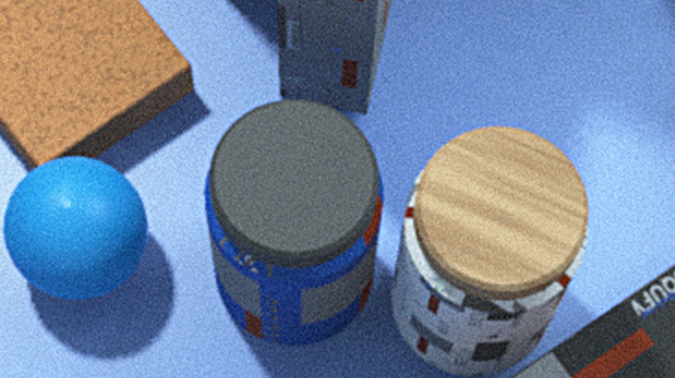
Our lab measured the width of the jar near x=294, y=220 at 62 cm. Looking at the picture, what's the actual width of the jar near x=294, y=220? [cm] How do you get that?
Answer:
62 cm can't be right, so I'll go by the picture.
Distance ≈ 63.1 cm
Edge pixels: (207, 223), (378, 223)
Size in the image = 378 - 207 = 171 px
Focal length ≈ 1750 px
Actual size = distance * size in the image / focal length = 63.1 * 171 / 1750 = 6.2 cm
